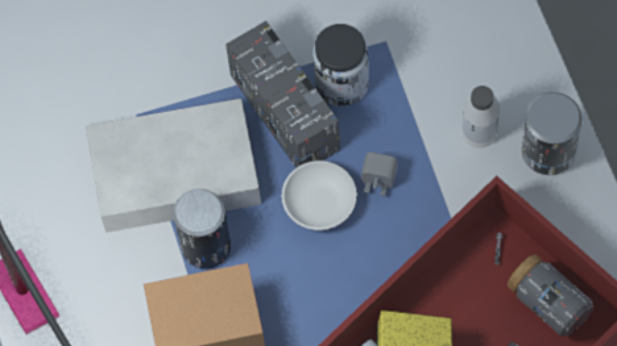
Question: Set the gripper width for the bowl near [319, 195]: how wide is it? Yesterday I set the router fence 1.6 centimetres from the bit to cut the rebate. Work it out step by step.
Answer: Depth ≈ 306.2 cm
Opposite edges: (282, 195), (355, 195)
Span in the image = 355 - 282 = 73 px
Focal length ≈ 2300 px
True span = depth * span in the image / focal length = 306.2 * 73 / 2300 = 9.7 cm
